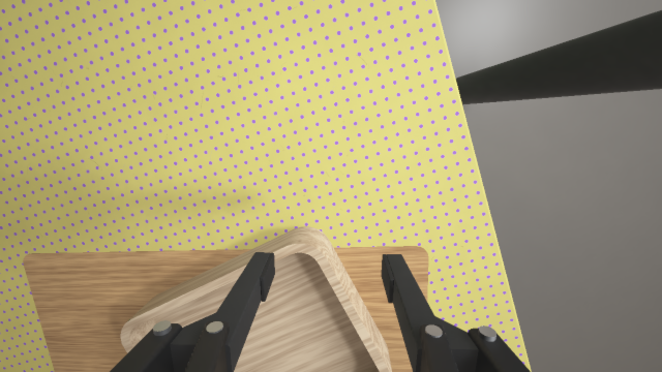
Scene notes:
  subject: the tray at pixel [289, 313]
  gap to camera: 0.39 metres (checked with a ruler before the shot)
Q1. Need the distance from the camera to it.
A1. 0.39 metres.

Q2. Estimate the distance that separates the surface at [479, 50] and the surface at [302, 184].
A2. 1.372 metres.

